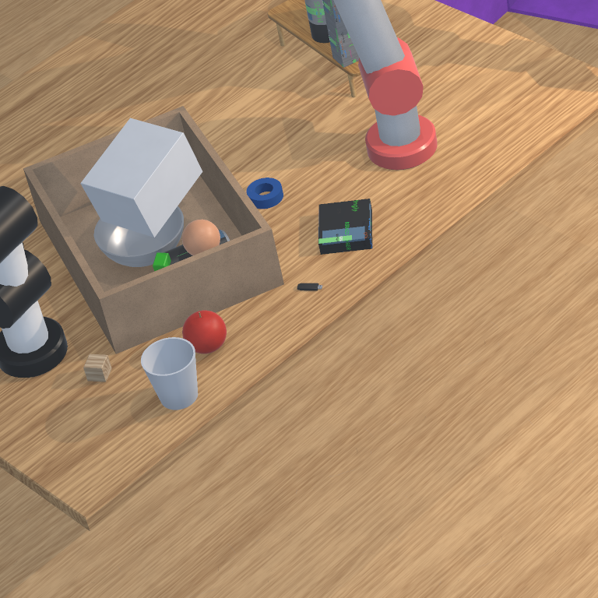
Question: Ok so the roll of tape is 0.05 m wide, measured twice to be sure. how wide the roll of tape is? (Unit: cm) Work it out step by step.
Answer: Real span = 5.0 cm, as given
Answer: 5.0 cm
